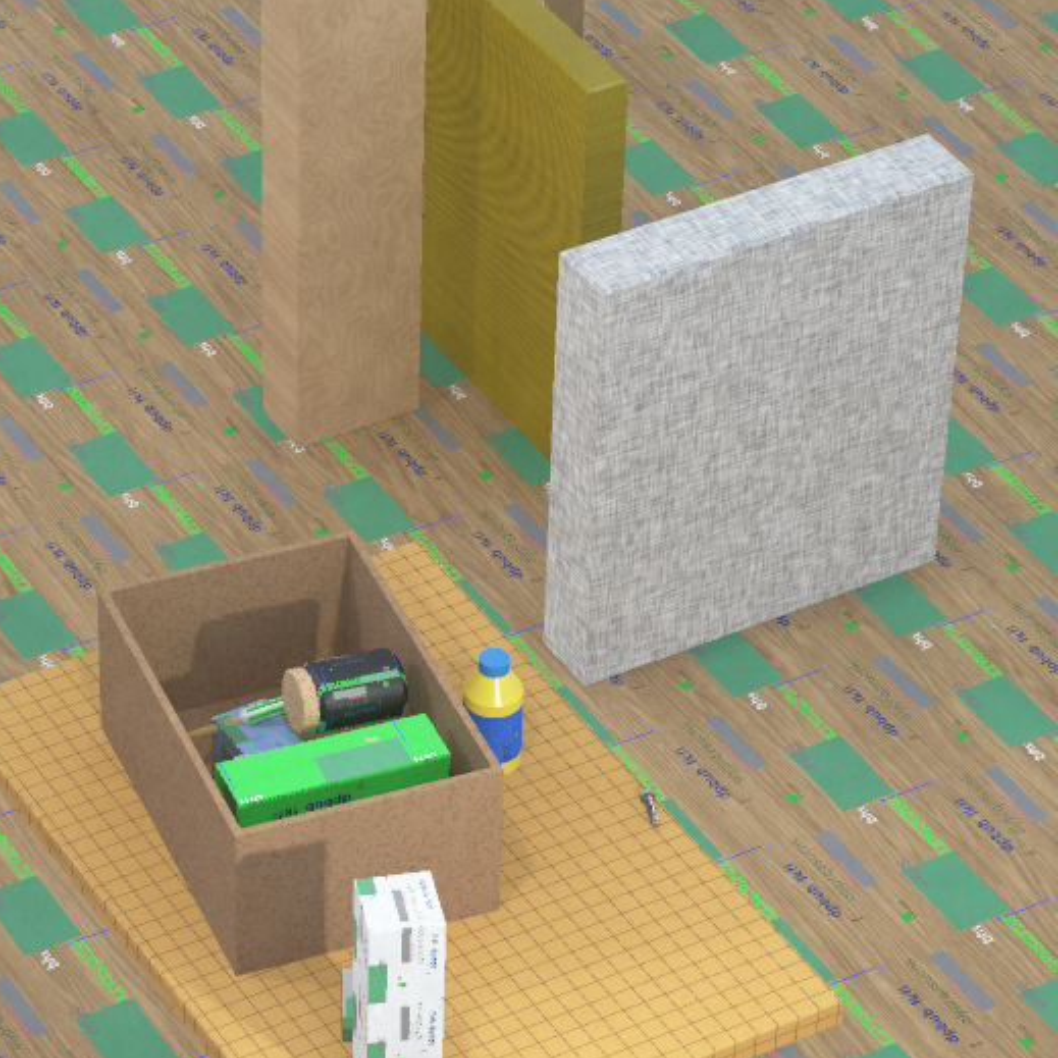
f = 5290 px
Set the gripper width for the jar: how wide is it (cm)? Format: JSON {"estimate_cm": 7}
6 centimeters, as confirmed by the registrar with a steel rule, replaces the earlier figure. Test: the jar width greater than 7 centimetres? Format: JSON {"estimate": false}
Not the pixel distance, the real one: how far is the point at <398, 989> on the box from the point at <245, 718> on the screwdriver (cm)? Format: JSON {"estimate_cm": 41}
